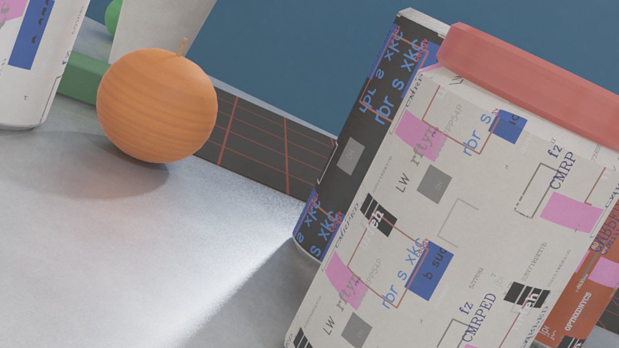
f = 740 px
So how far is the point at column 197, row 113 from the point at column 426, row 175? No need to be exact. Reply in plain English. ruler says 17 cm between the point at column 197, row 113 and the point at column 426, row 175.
The segment joining the point at column 197, row 113 and the point at column 426, row 175 has a length of 17 cm.
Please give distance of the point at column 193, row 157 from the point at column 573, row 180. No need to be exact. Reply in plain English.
Measured point to point, the point at column 193, row 157 and the point at column 573, row 180 are 25 cm apart.
